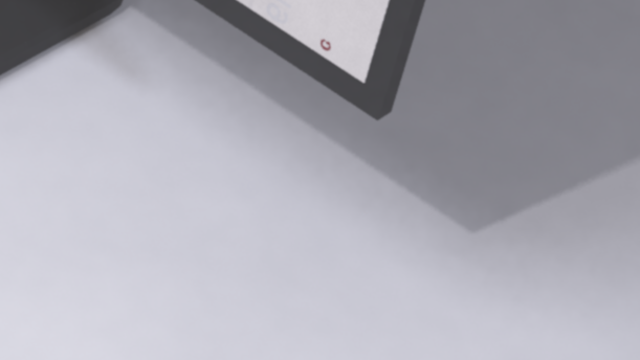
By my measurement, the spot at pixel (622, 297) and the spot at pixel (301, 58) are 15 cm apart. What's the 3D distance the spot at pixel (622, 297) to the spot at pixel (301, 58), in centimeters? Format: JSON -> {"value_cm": 15}
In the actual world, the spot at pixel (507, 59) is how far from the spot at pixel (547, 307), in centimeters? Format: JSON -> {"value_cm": 13.5}
